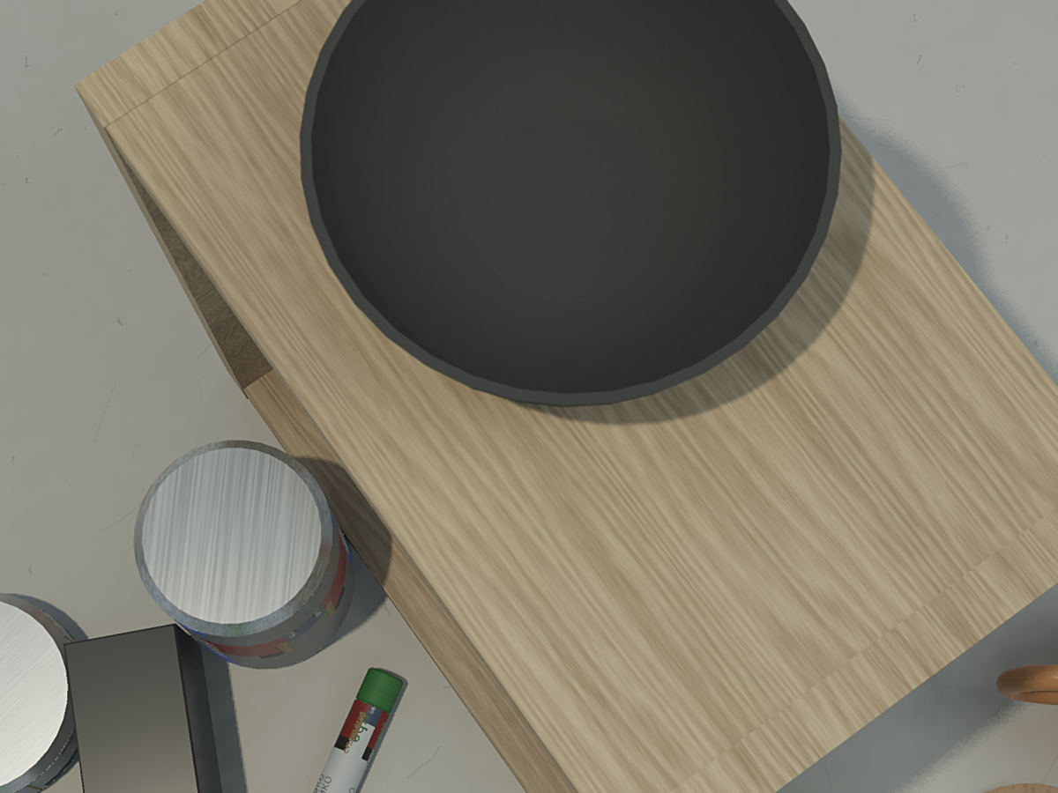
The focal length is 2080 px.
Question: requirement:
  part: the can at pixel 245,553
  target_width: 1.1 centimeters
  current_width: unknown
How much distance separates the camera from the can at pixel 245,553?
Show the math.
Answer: Actual size ≈ 7.2 cm
Edge pixels: (183, 628), (313, 478)
Size in the image = √((313 − 183)² + (628 − 478)²) = 198 px
Depth = focal length × actual size ÷ size in the image = 2080 × 7.2 ÷ 198 = 75.6 cm
